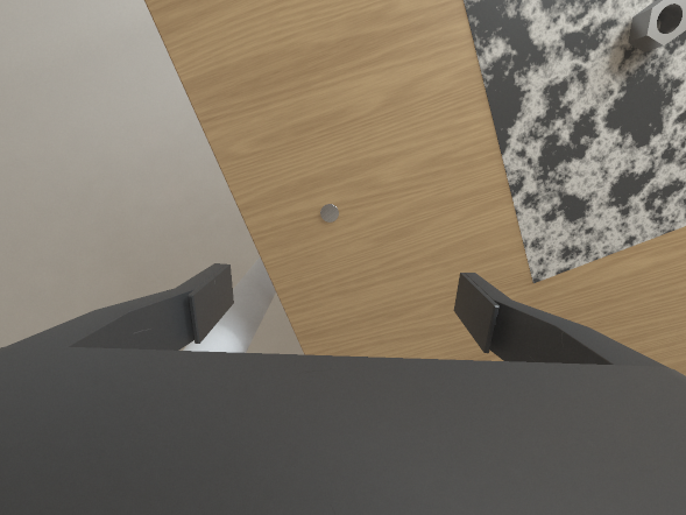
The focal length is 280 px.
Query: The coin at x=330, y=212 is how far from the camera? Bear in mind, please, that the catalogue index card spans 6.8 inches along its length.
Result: approximately 14 inches
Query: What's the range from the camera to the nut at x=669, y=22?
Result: approximately 11 inches
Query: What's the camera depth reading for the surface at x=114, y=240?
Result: approximately 46.4 inches
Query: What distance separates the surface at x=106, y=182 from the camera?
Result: approximately 43.3 inches
